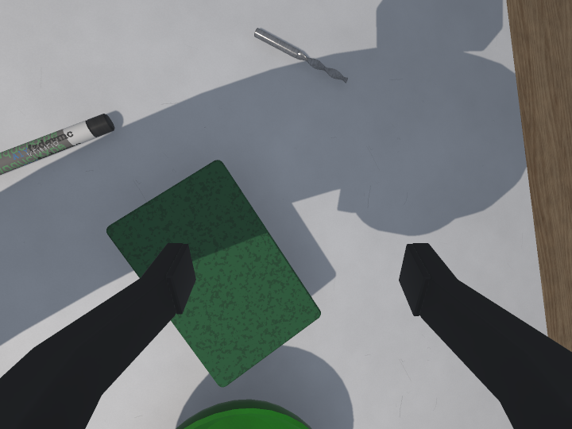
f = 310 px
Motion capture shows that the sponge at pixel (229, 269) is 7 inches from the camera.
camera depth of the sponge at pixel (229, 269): 7 inches.
